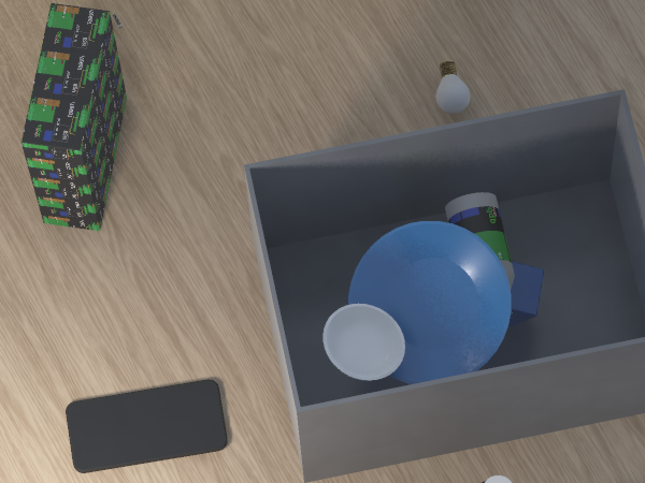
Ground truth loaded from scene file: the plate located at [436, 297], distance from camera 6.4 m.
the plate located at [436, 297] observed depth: 6.4 m.
